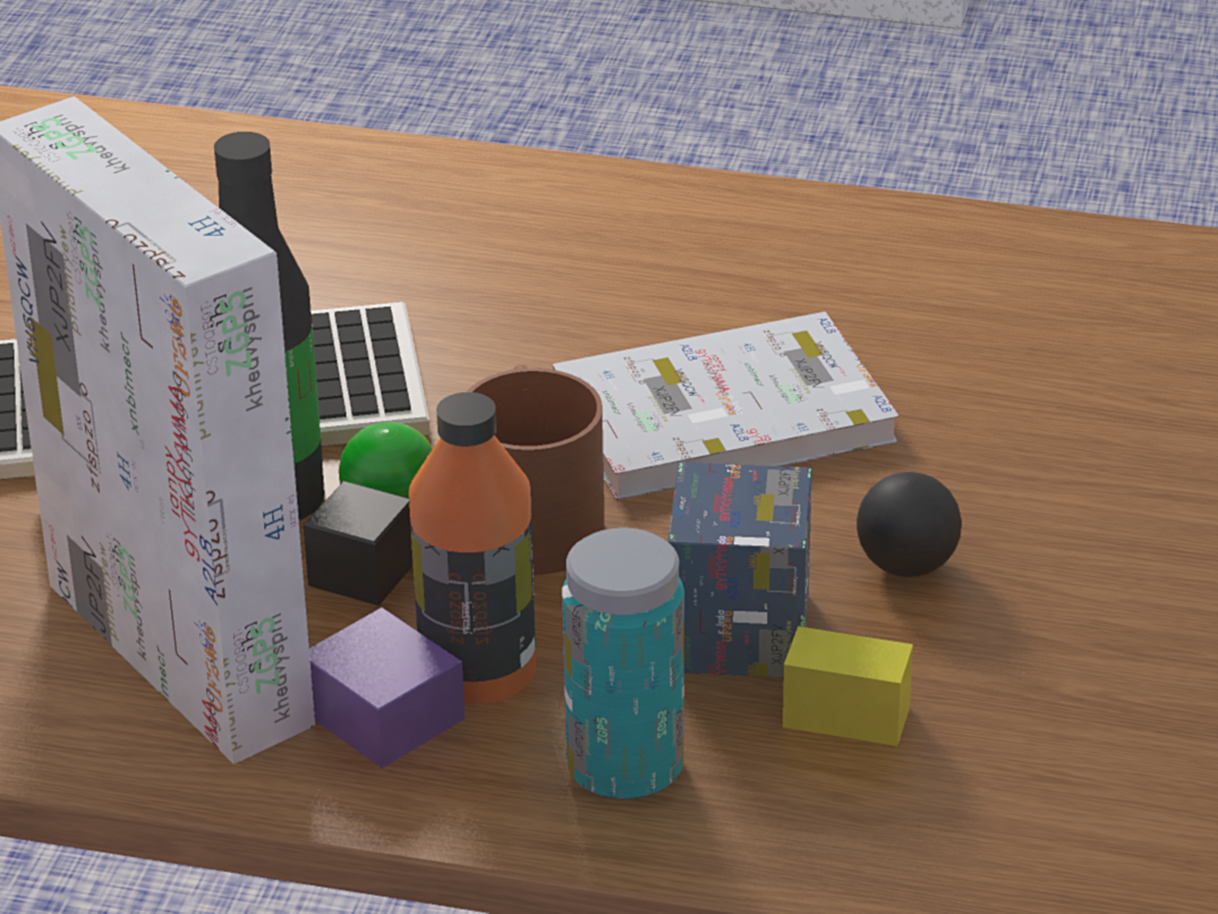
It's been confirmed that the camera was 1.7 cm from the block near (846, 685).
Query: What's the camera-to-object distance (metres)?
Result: I think there's been a mix-up: it looks like 1.72 meters, not 1.7 cm.
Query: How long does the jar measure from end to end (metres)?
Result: 0.14 meters
